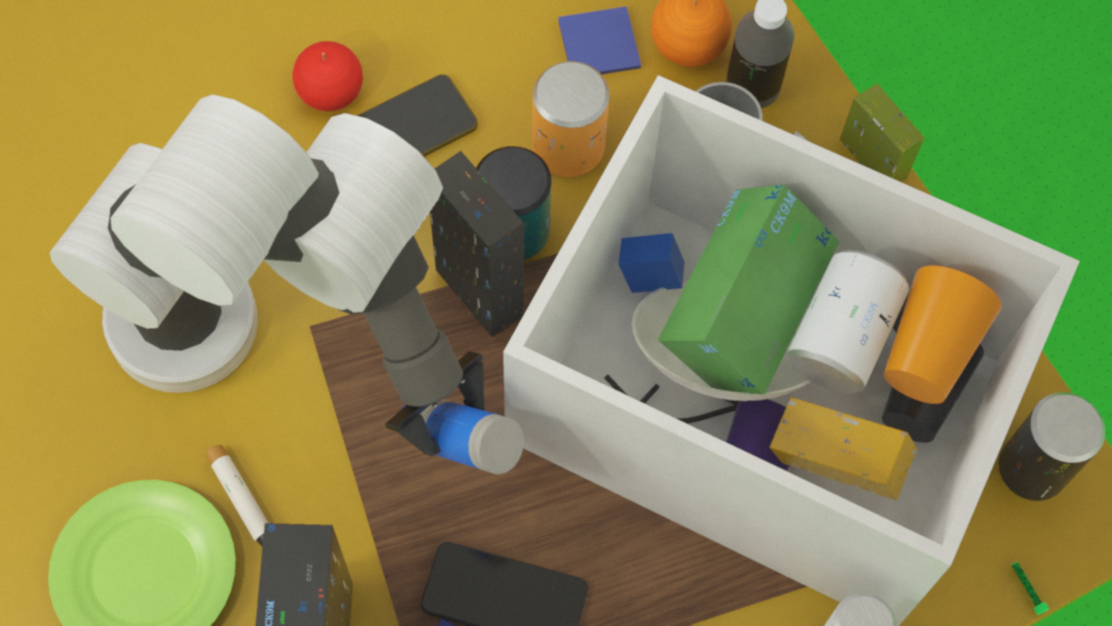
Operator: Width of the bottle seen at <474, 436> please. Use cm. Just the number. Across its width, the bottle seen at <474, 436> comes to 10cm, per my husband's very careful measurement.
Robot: 10
